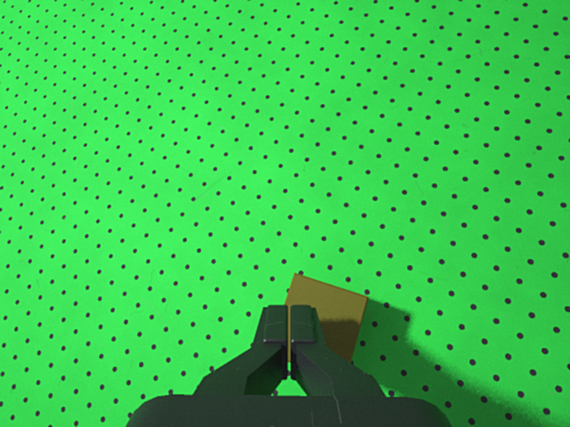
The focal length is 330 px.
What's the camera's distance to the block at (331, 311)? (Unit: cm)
17.3cm
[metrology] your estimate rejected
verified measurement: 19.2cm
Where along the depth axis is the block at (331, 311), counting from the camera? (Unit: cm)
19.2cm
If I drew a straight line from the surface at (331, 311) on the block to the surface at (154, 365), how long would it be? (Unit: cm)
14.2cm
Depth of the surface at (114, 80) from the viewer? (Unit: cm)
31.3cm
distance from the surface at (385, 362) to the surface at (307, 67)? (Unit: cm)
23.4cm
